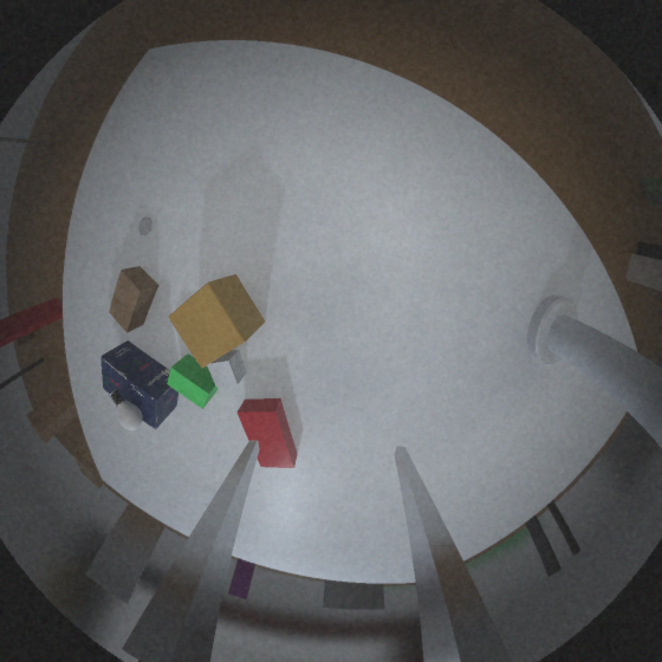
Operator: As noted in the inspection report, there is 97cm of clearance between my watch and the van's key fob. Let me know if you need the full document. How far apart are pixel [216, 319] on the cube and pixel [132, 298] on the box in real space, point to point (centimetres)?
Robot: Around 12.8cm
